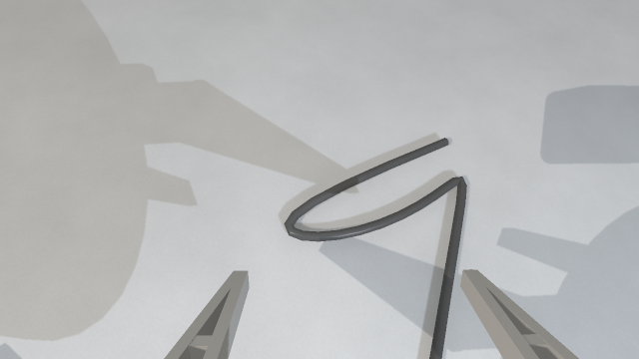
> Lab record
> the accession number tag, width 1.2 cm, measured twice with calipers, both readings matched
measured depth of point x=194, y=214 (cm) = 14
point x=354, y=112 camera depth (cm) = 18
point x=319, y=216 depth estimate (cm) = 15
